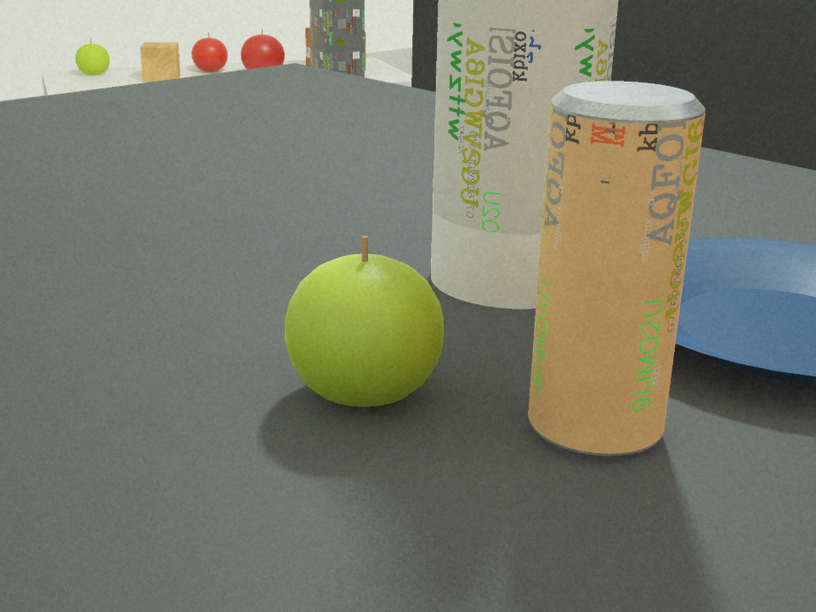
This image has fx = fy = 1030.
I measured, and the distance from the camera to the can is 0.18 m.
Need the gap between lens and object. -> 0.18 m
